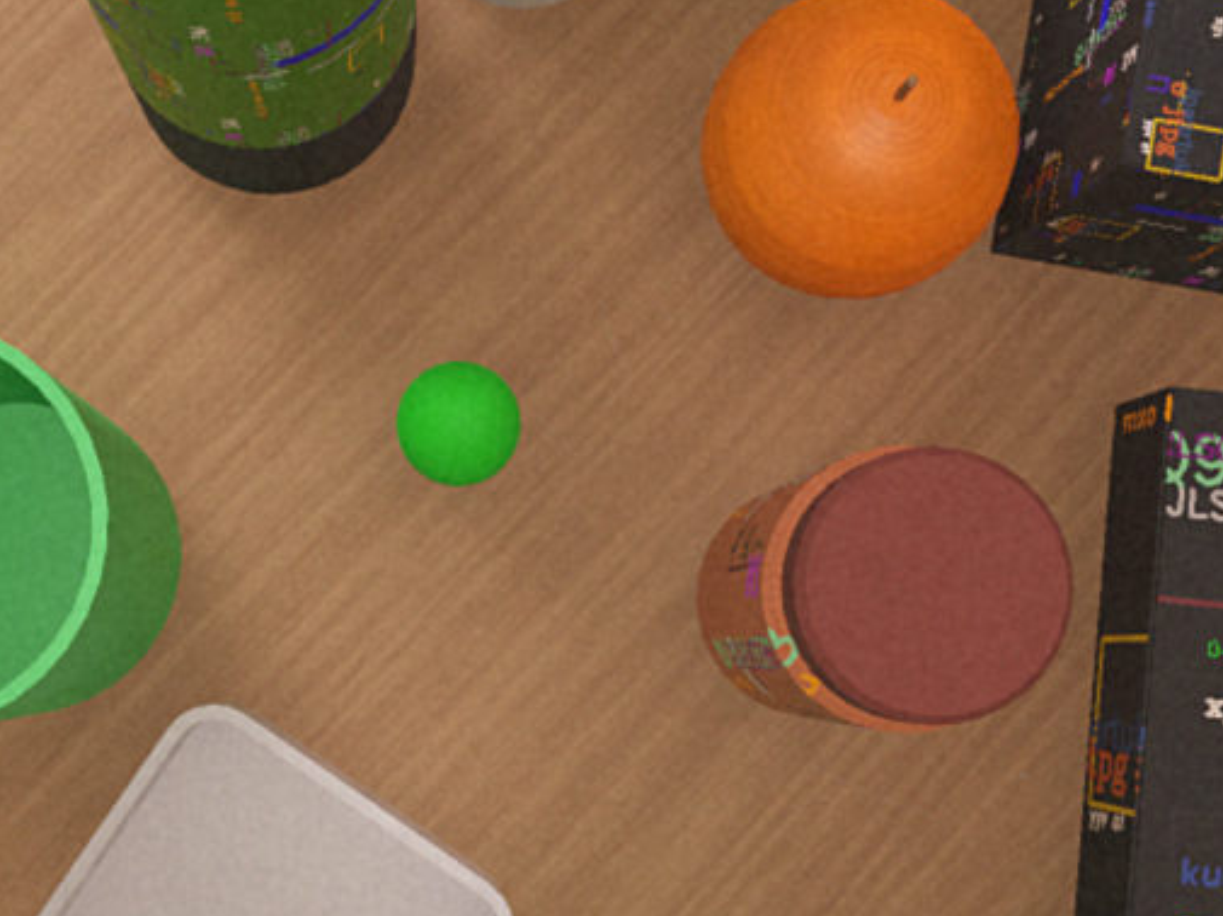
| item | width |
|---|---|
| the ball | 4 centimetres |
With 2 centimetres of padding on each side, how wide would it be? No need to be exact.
That would be 8 centimetres.
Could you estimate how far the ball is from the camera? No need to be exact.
52 centimetres from the camera.
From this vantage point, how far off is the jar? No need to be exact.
43 centimetres.
